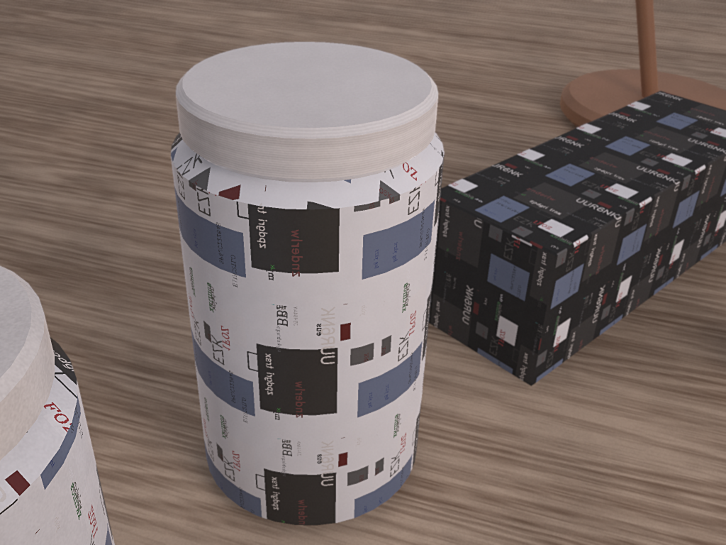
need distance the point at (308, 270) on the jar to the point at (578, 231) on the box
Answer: 5.8 inches.
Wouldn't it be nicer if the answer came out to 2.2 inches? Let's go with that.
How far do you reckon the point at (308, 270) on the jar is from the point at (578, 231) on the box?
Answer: 5.8 inches.
